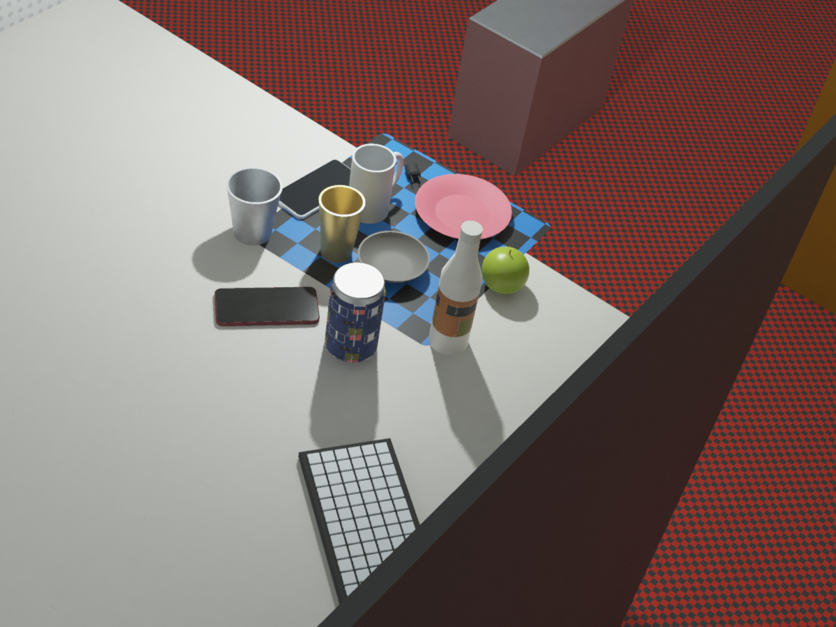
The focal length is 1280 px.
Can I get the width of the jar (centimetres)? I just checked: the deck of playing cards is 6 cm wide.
Something like 8 cm.

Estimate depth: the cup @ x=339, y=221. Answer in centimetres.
I'd estimate 194 cm.

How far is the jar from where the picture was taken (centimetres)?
It's roughly 179 cm from the lens.

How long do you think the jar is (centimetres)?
That's around 15 cm.

